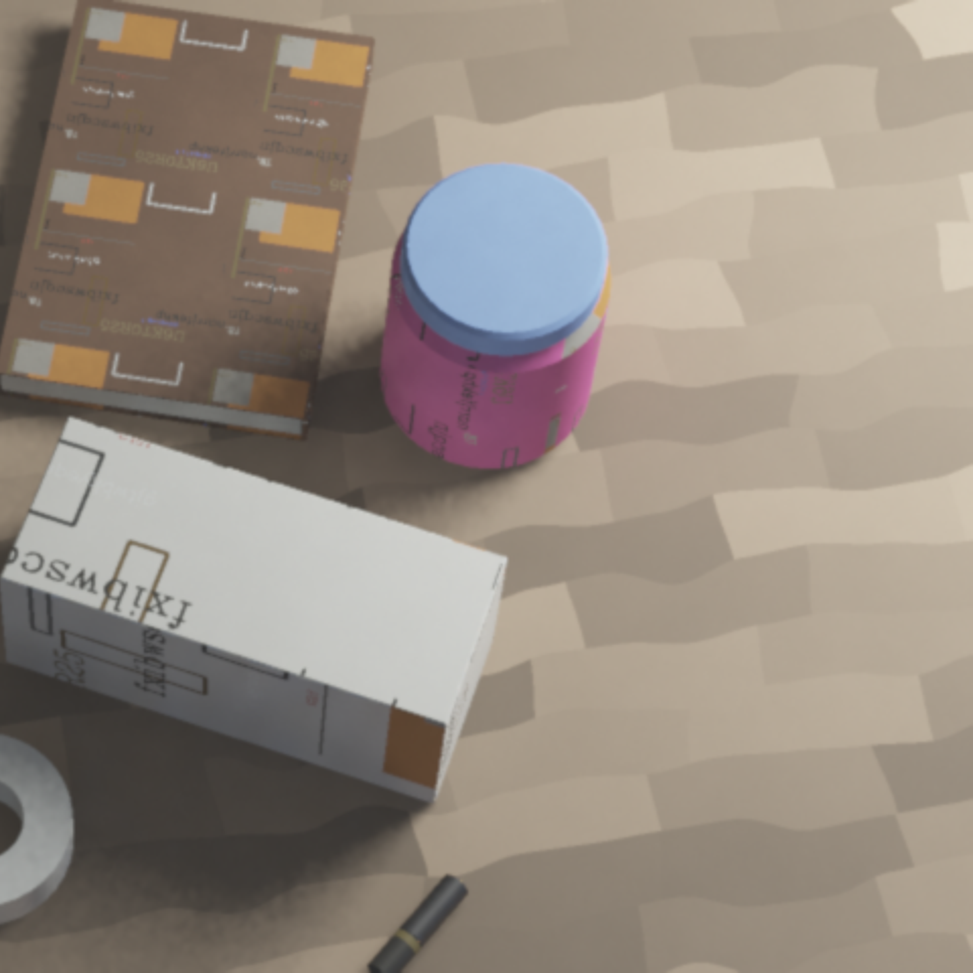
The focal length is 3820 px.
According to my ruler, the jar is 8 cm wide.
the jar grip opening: 8 cm
